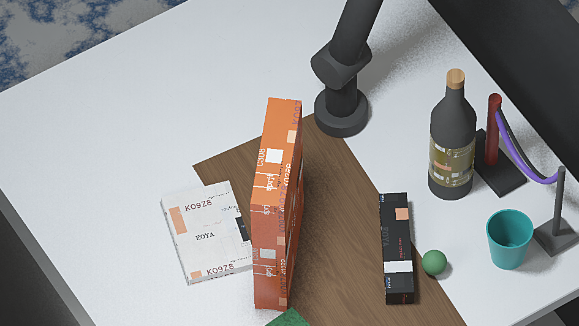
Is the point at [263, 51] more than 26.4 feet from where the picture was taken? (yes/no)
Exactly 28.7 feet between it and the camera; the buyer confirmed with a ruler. Yes.
